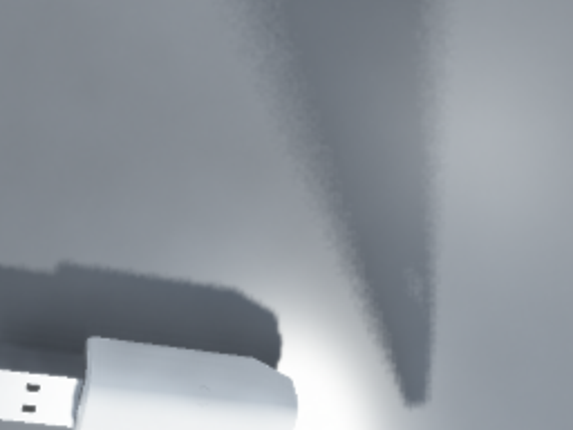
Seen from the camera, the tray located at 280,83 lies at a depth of 104mm.
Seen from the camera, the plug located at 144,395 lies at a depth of 108mm.
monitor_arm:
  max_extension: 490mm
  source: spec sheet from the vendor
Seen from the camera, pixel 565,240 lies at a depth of 124mm.
